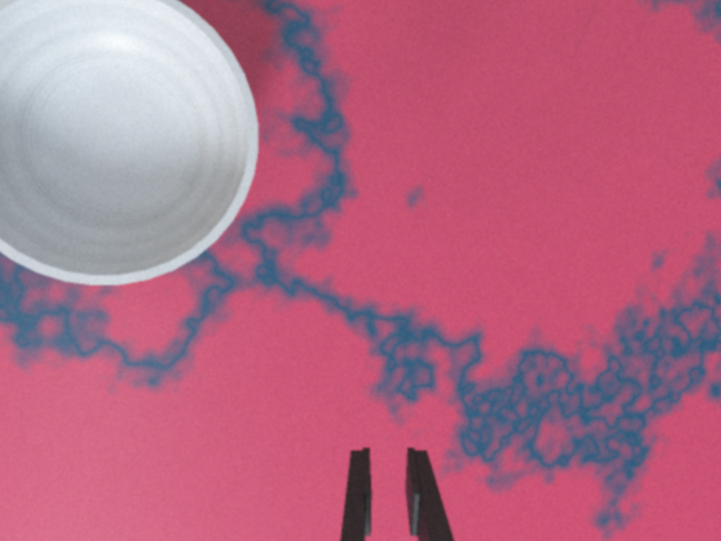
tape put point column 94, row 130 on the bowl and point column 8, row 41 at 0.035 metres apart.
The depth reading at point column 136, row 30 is 0.19 metres.
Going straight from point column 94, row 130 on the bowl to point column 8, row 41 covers 0.035 metres.
